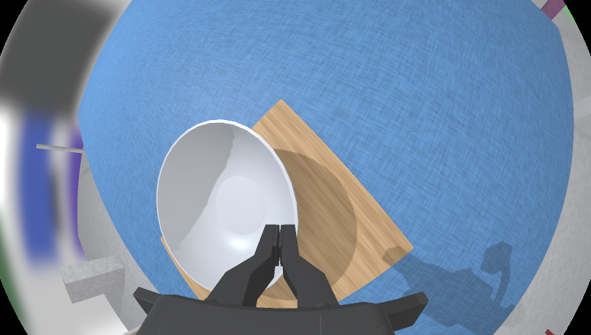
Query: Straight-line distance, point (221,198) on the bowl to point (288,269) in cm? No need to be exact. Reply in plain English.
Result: Taking depth into account, point (221,198) on the bowl and point (288,269) are 21 centimetres apart.
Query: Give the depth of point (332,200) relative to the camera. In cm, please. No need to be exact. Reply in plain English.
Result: Seen from the camera, point (332,200) lies at a depth of 22 centimetres.
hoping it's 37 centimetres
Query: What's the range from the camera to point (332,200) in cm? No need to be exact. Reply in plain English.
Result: Seen from the camera, point (332,200) lies at a depth of 22 centimetres.
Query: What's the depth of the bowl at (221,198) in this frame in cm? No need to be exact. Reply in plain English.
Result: The z-distance from the camera to the bowl at (221,198) is 26 centimetres.
